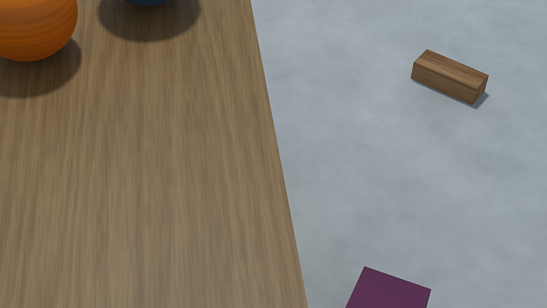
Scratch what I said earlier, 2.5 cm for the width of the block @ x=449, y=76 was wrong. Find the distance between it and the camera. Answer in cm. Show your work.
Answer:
True size ≈ 3.3 cm
Edges: (442, 92), (455, 60)
Apparent size = √((455 − 442)² + (92 − 60)²) = 35 px
Focal length ≈ 850 px
Depth = focal length × true size ÷ apparent size = 850 × 3.3 ÷ 35 = 80.1 cm
